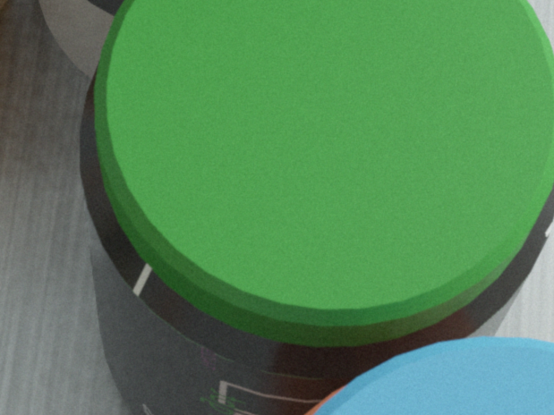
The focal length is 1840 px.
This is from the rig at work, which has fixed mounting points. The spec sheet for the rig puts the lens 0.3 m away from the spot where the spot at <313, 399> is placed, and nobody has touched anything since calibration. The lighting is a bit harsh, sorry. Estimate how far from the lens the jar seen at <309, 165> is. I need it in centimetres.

27.9 centimetres.

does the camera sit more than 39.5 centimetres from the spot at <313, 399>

No

